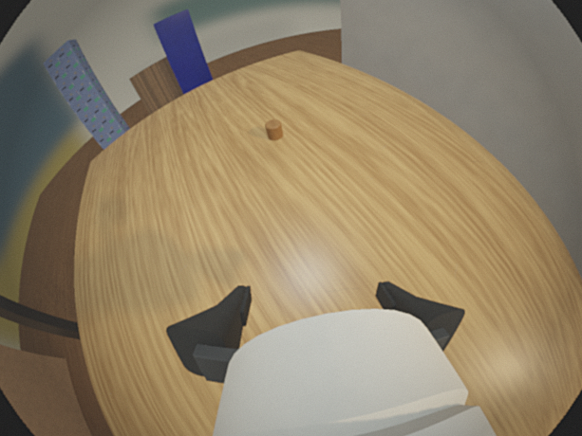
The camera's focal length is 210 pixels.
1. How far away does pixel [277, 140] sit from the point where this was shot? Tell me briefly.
That's 29.8 centimetres.
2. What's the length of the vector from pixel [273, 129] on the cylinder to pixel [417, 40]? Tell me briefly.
Estimated: 52.7 centimetres.
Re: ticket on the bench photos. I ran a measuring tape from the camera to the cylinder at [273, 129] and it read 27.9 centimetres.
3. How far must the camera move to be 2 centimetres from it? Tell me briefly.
It works out to 25.9 centimetres.
